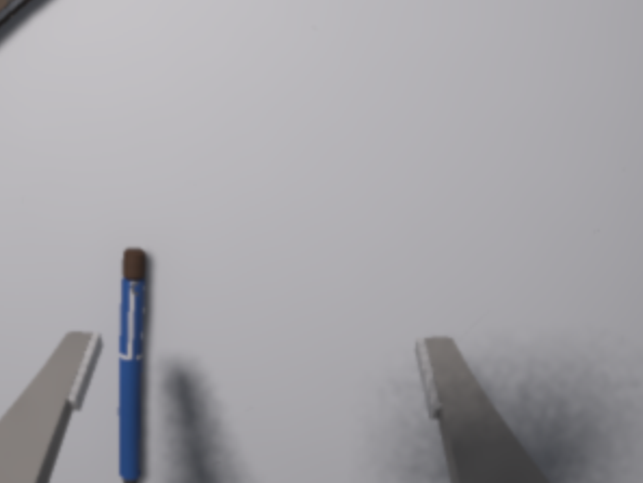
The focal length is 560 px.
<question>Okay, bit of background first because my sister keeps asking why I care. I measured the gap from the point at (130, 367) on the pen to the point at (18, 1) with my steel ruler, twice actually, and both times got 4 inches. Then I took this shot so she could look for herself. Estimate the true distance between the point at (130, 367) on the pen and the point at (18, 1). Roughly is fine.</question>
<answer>4 inches, going by the figure you gave.</answer>
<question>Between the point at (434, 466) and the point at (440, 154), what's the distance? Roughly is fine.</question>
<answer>I get 4 inches.</answer>
